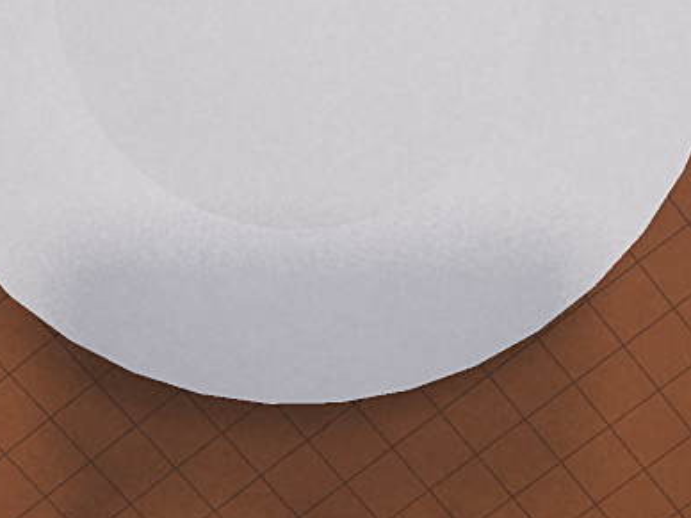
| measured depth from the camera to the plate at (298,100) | 43.5 centimeters |
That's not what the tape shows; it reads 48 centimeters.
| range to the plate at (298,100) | 48 centimeters |
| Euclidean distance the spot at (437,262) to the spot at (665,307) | 8.2 centimeters |
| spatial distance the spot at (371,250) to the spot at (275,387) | 5.5 centimeters |
